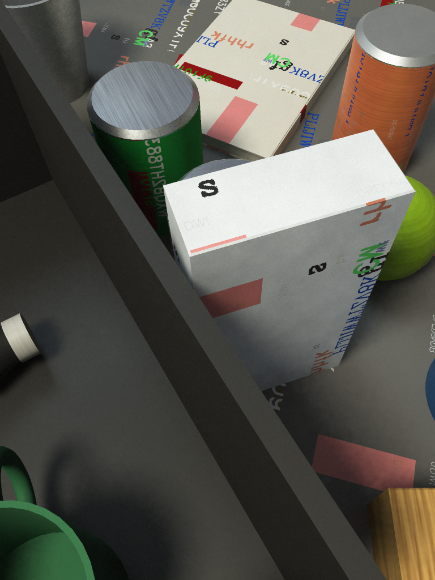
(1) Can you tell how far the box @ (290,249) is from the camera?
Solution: 8.8 inches.
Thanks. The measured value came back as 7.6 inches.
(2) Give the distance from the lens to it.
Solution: 7.6 inches.
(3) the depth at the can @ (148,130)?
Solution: 11.5 inches.
